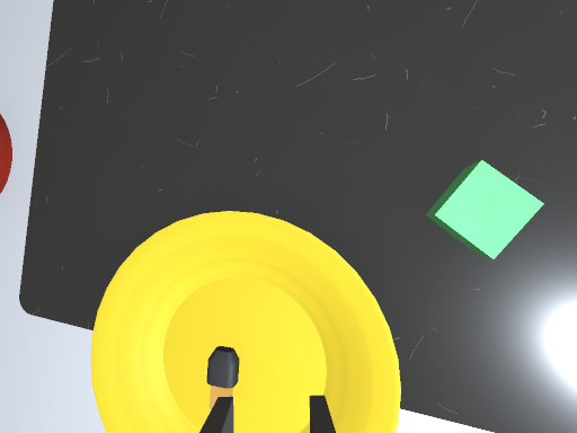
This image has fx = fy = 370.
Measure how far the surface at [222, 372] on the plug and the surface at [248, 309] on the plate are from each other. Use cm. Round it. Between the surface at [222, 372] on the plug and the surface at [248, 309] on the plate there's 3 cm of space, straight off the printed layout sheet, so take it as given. 3 cm
